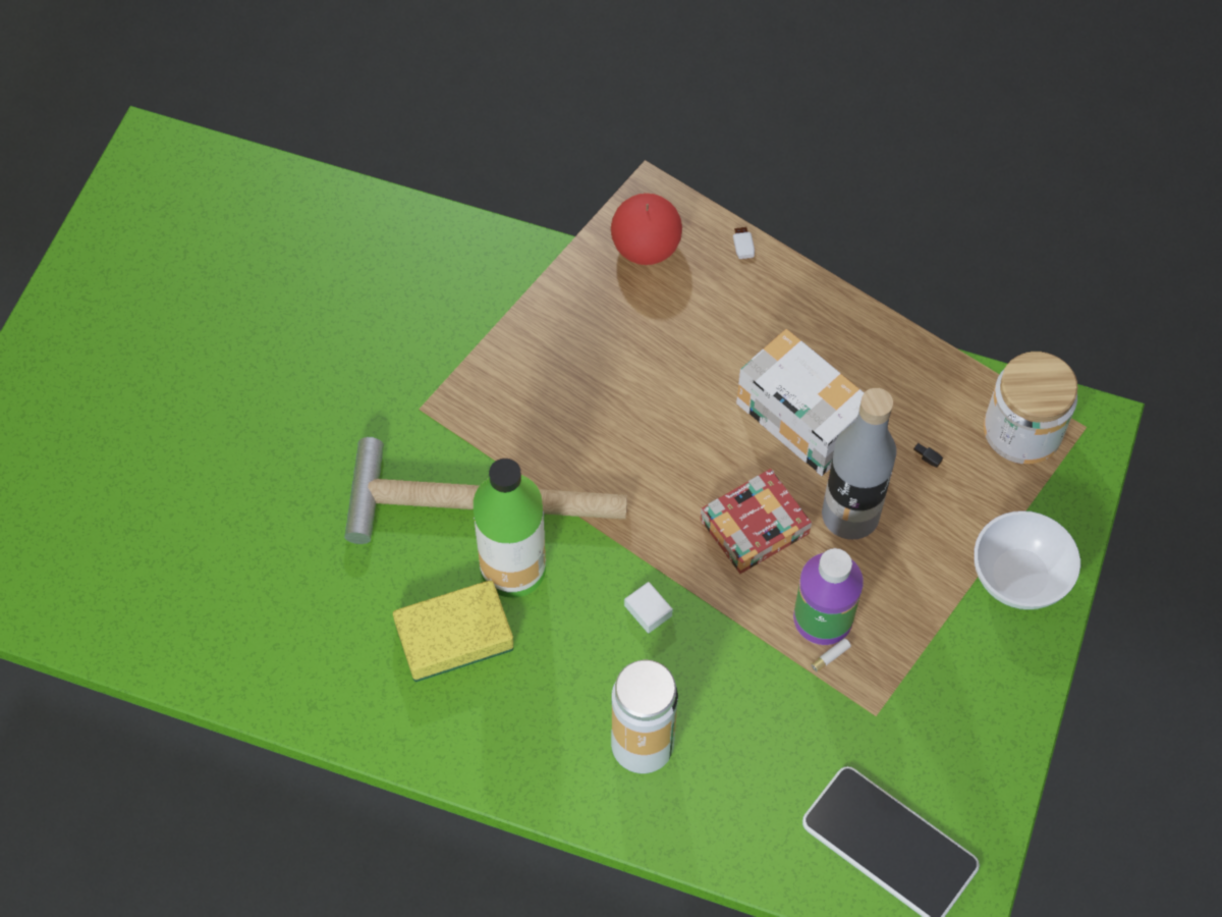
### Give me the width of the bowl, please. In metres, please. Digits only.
0.1

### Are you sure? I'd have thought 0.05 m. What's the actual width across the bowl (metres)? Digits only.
0.1

